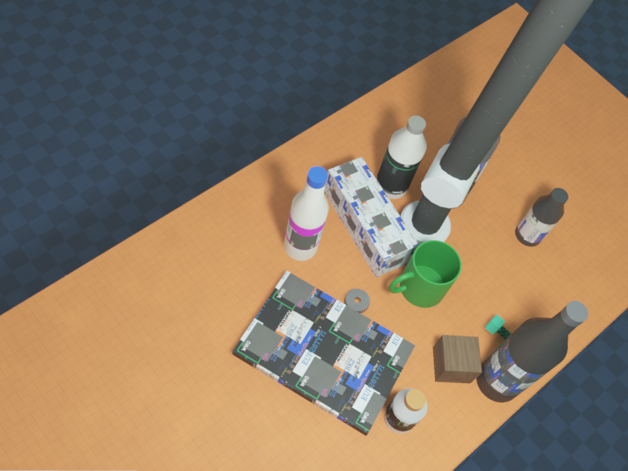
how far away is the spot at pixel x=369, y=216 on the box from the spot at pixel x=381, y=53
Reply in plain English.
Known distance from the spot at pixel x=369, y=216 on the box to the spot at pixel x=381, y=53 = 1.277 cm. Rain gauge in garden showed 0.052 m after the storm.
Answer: About 1.277 m, going by the photo. Is 1.277 cm a typo?
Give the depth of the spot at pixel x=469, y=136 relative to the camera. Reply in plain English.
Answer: 1.061 m, roughly.
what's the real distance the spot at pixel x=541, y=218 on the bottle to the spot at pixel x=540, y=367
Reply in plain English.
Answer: Looks like 0.323 m.
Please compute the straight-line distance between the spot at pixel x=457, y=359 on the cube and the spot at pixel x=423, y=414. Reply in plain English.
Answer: Close to 0.117 m.
